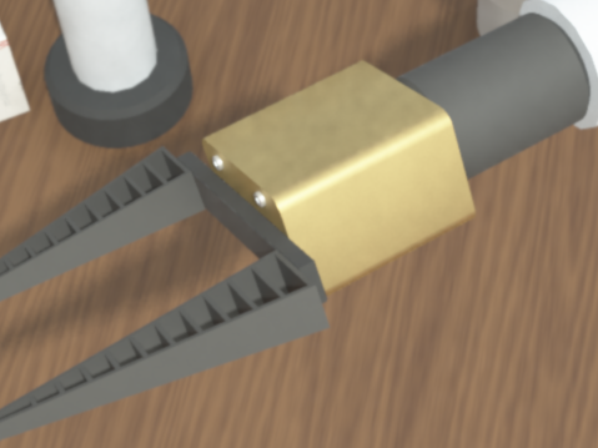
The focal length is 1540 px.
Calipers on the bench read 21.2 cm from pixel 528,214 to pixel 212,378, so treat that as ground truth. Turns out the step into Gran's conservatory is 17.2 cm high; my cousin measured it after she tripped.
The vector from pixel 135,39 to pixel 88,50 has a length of 2.9 cm.
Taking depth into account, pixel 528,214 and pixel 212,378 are 21.2 cm apart.
